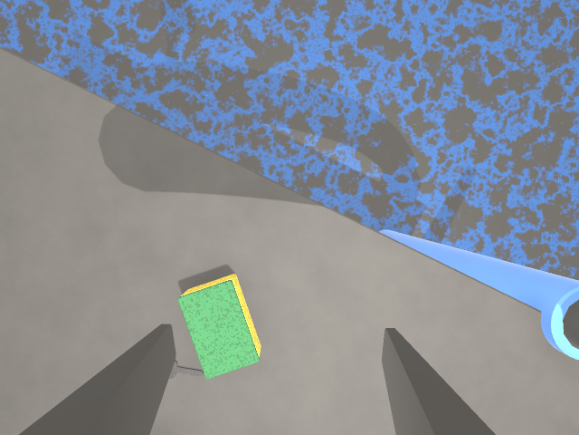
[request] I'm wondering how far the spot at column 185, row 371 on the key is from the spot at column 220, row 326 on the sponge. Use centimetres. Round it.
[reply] Approx. 9cm
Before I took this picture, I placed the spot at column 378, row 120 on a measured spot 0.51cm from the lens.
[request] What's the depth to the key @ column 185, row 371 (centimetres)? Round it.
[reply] Approx. 44cm
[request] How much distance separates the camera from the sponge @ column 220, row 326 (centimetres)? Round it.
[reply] Approx. 40cm
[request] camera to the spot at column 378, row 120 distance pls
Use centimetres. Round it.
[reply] That 0.51cm doesn't fit this picture. I'd estimate 128cm.
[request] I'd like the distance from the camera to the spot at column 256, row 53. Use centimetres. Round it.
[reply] Approx. 126cm
